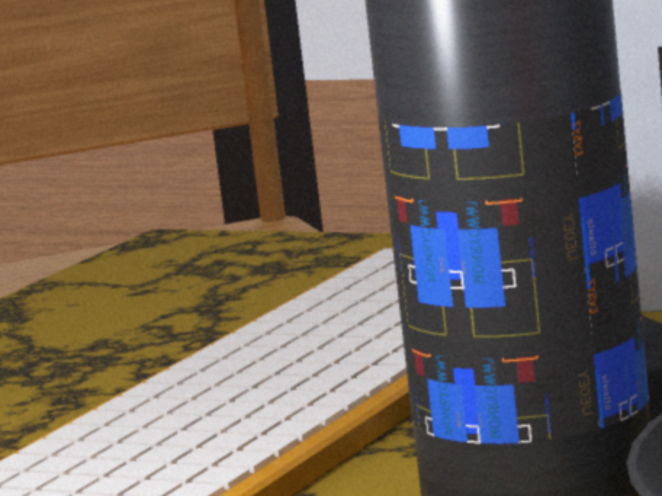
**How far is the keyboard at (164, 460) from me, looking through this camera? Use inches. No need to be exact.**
41 in

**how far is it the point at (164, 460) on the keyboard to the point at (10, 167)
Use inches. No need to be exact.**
194 in

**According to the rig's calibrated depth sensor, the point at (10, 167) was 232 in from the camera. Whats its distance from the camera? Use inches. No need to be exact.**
232 in

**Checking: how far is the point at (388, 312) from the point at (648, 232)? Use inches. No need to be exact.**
5 in

